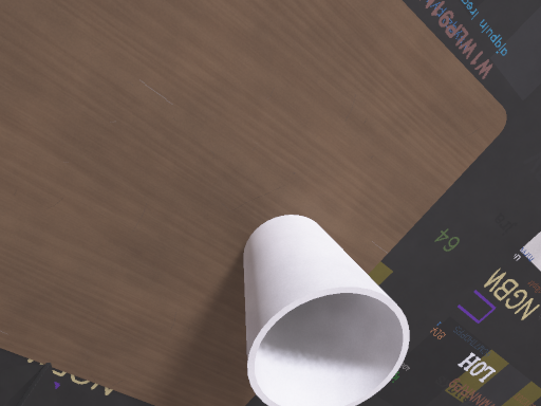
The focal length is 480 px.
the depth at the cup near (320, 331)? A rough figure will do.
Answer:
Approximately 25 cm
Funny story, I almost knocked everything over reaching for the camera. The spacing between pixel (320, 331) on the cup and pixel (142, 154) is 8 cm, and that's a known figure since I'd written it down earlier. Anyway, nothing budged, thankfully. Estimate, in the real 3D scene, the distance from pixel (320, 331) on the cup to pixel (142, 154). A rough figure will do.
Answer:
8 cm
